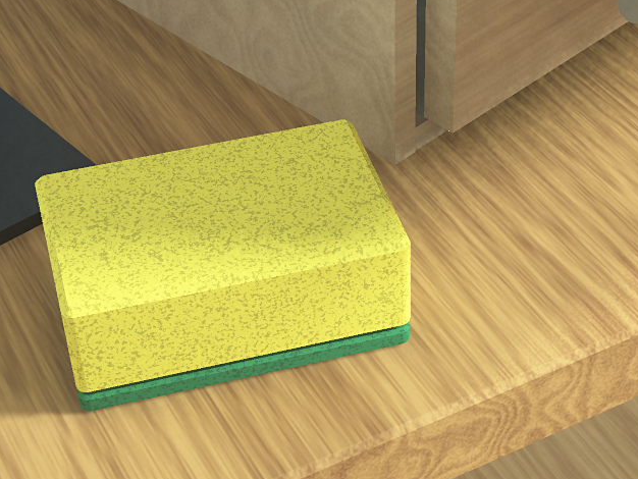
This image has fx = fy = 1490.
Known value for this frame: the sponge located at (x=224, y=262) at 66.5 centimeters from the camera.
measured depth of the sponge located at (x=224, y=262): 66.5 centimeters
